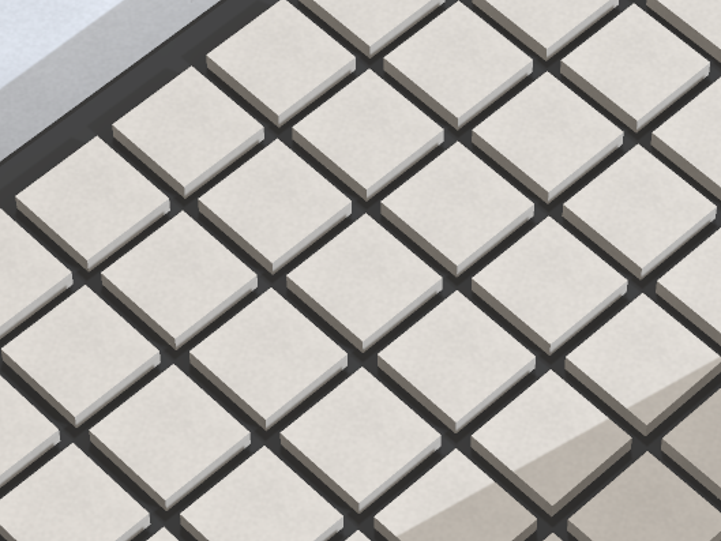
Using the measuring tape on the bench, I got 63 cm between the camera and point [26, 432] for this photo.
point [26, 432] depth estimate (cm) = 63
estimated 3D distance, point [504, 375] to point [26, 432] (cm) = 8.8
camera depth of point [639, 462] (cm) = 62.6
